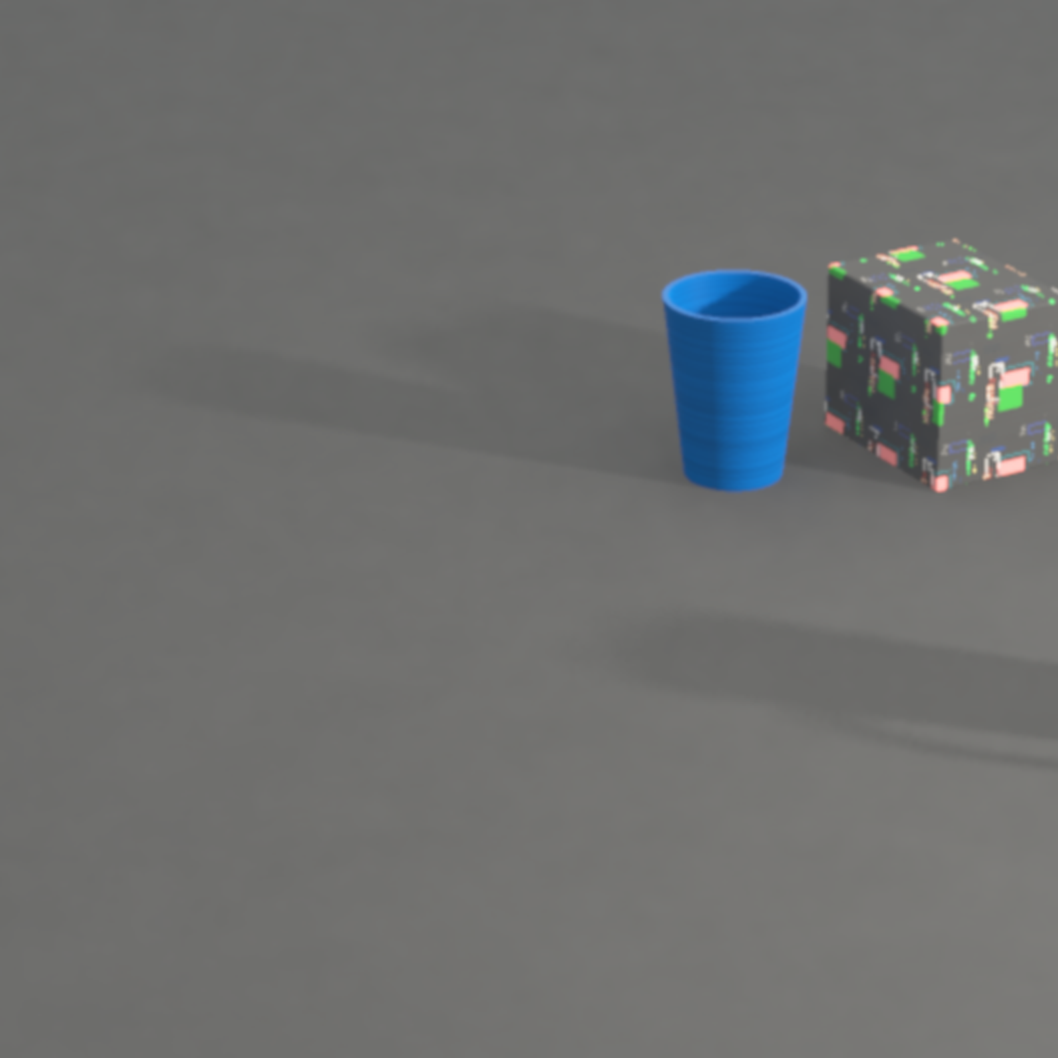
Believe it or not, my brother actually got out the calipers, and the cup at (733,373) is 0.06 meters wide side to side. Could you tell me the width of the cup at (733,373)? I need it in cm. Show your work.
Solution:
Real size ~ 6.0 cm, as given
Answer: 6.0 cm
